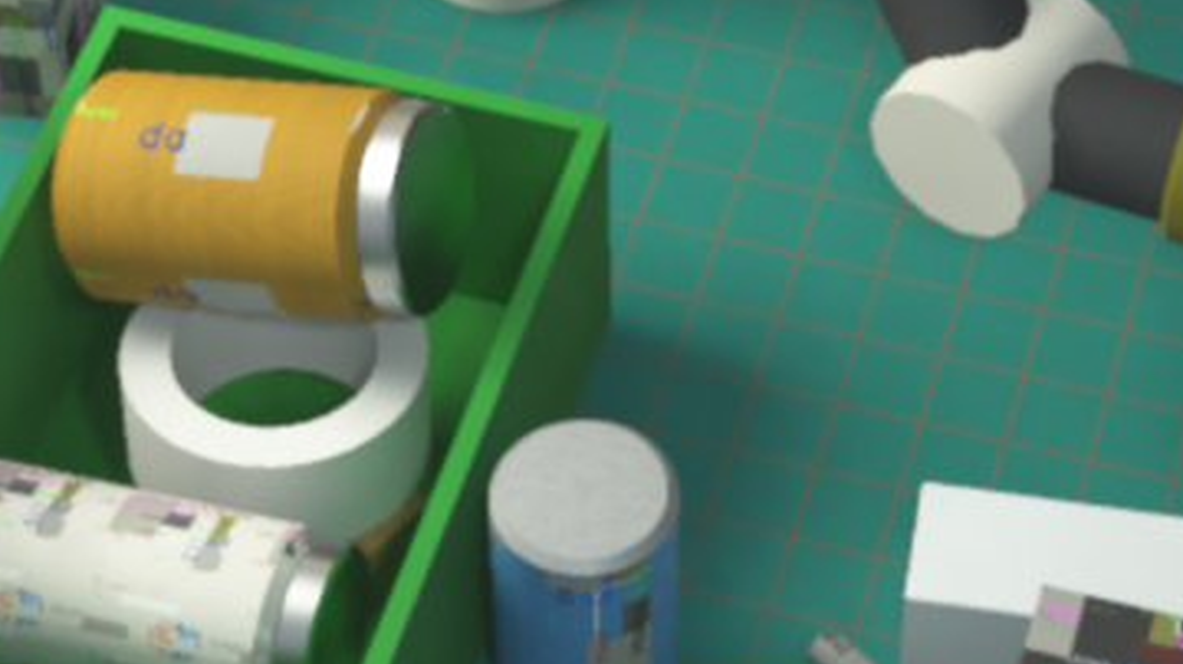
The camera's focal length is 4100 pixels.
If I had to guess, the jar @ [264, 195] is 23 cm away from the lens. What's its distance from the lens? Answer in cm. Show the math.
True size ≈ 15.1 cm
Edges: (53, 178), (472, 213)
Size in pixels = √((472 - 53)² + (213 - 178)²) = 420 px
Depth = focal length × true size / size in pixels = 4100 × 15.1 / 420 = 147.4 cm
